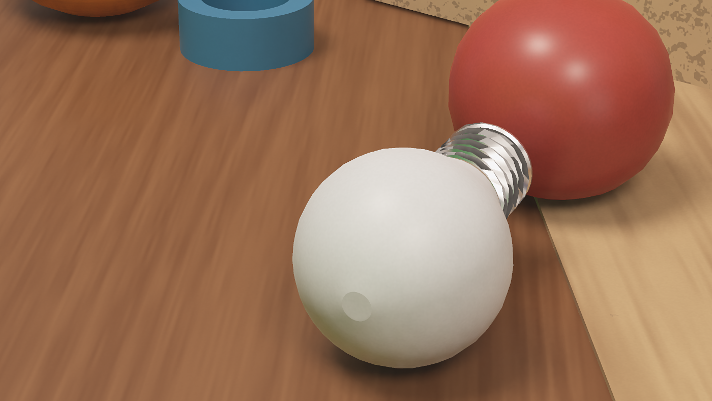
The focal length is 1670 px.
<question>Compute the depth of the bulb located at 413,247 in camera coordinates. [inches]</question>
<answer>roughly 14.6 inches</answer>
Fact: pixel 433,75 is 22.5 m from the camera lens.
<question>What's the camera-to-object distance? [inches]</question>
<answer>That 22.5 m doesn't fit this picture. I'd estimate 22.5 inches.</answer>
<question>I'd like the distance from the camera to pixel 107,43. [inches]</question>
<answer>roughly 23.5 inches</answer>
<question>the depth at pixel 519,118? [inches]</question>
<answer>roughly 17.6 inches</answer>
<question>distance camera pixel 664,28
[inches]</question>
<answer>roughly 22 inches</answer>
